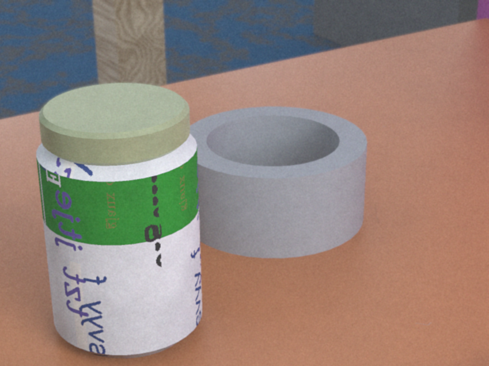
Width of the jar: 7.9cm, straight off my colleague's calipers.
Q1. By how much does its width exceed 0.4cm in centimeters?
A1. It works out to 7.5cm.

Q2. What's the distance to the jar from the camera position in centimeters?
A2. 49cm.

